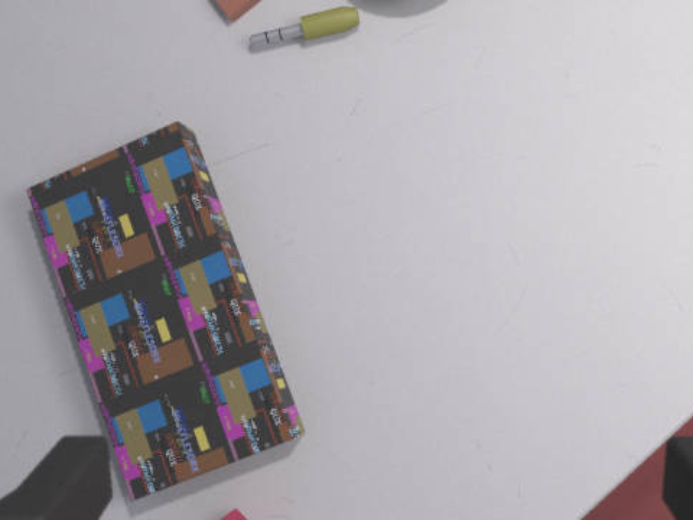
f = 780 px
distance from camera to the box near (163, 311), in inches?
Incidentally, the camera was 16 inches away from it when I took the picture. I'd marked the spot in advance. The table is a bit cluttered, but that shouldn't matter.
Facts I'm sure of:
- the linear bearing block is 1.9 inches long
16
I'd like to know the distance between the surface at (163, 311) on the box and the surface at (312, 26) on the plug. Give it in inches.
6.6
